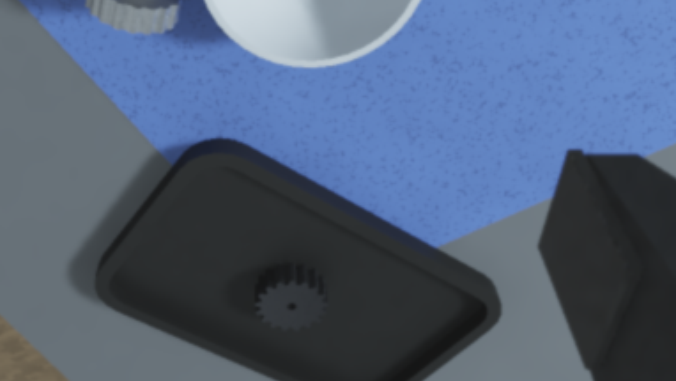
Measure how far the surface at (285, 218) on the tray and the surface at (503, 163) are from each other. 0.115 m
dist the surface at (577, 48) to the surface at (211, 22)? 0.167 m
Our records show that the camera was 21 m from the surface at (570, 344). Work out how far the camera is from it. 21 m can't be right. It looks like about 0.499 m.
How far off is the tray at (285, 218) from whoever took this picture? 0.41 m
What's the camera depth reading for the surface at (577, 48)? 0.361 m
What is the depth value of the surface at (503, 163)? 0.401 m
